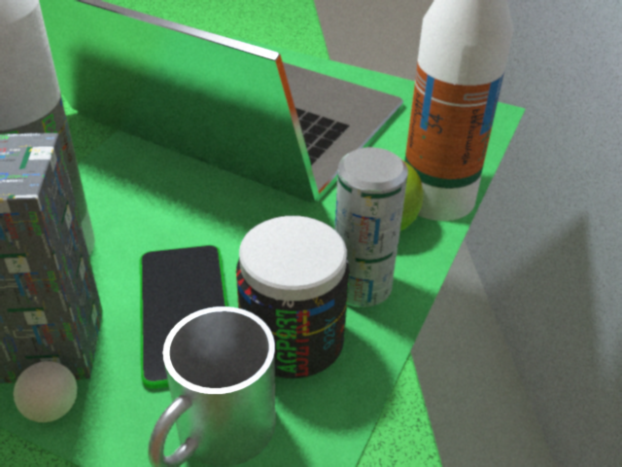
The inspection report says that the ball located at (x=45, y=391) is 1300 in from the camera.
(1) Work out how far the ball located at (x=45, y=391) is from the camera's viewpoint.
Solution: About 19.6 in, going by the photo. Is 1300 in a typo?
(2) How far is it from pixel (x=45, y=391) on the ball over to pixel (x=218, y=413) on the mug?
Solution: 5.2 in
